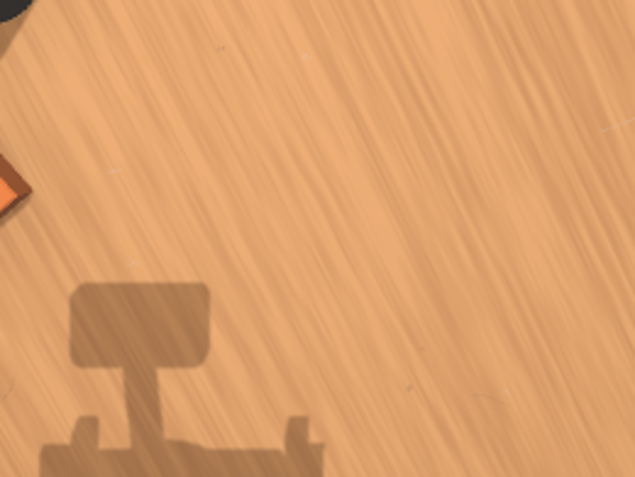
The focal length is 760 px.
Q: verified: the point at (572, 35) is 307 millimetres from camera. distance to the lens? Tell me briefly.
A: Relative to the camera, the point at (572, 35) sits at a depth of 307 millimetres.
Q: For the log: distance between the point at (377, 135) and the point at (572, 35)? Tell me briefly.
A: Between the point at (377, 135) and the point at (572, 35), the distance is 84 millimetres.
